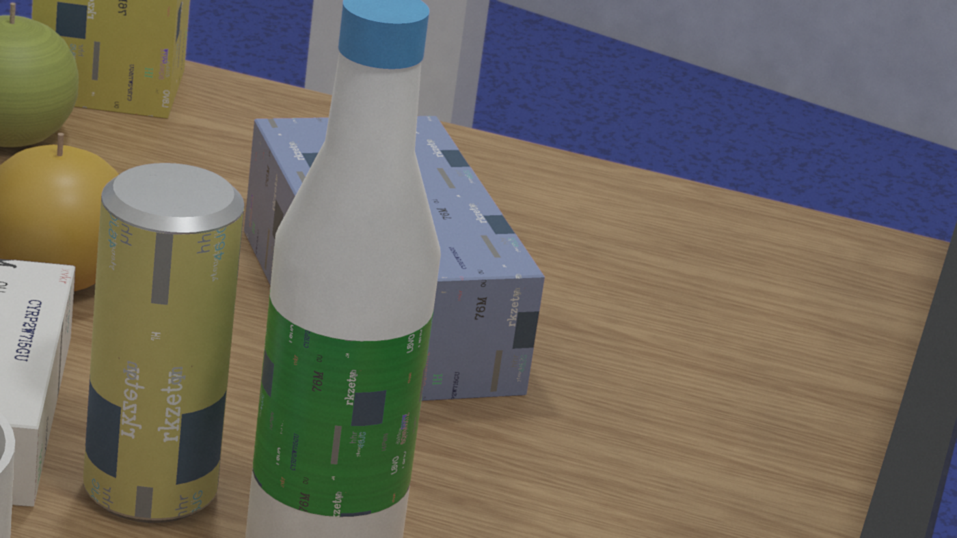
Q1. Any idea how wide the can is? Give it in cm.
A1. 5.2 centimetres

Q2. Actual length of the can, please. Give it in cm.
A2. 14 centimetres

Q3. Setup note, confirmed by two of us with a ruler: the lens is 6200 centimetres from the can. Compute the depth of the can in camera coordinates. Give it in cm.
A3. It looks closer to 96.1 centimetres, so I'd double-check that 6200 centimetres.

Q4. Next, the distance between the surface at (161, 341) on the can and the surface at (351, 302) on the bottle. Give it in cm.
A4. 9.1 centimetres

